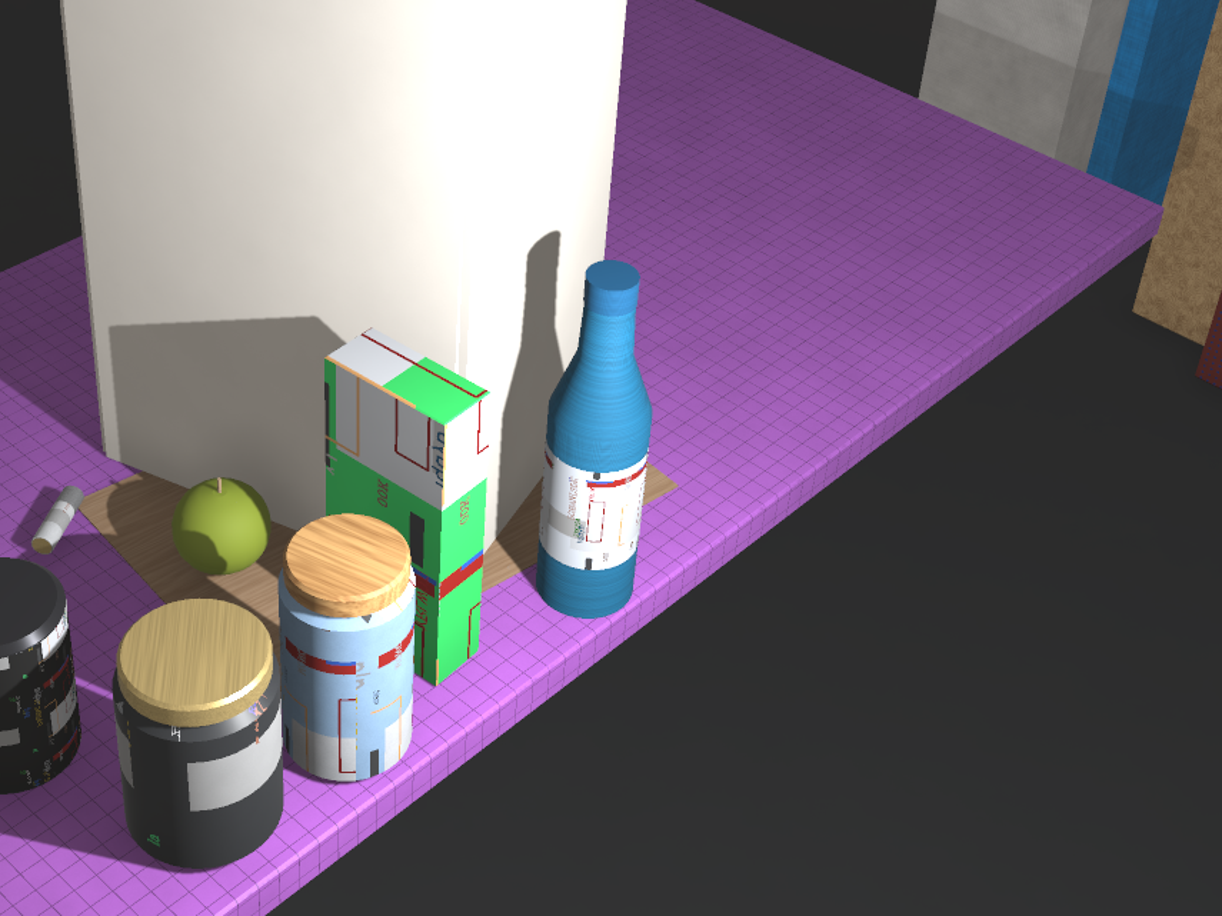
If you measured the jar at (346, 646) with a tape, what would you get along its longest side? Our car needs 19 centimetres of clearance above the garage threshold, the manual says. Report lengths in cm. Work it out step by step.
Depth ≈ 103.0 cm
Opposite edges: (347, 515), (347, 780)
Span in pixels = 780 − 515 = 265 px
Focal length ≈ 1930 px
Physical span = depth × span in pixels / focal length = 103.0 × 265 / 1930 = 14.1 cm
